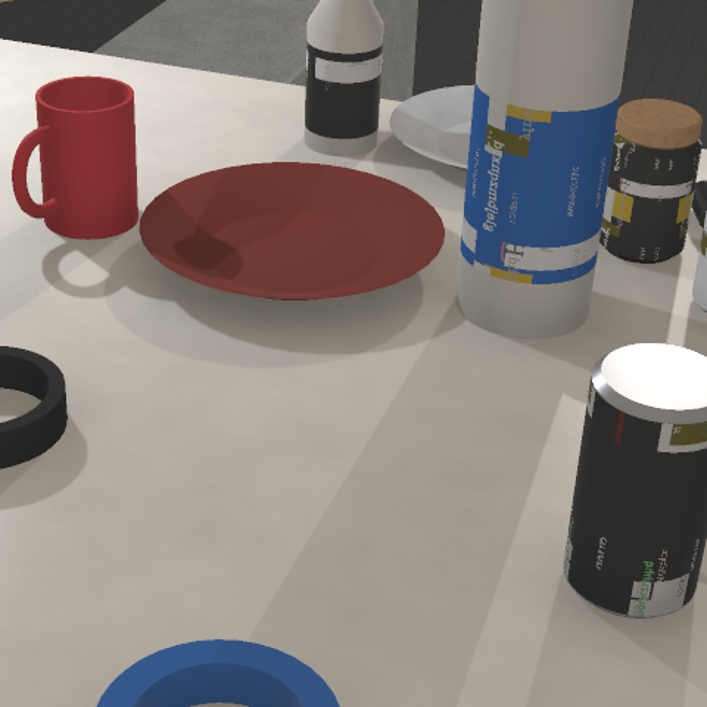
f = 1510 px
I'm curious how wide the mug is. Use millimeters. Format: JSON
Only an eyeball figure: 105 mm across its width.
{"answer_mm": 89}
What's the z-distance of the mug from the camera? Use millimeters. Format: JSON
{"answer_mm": 1032}
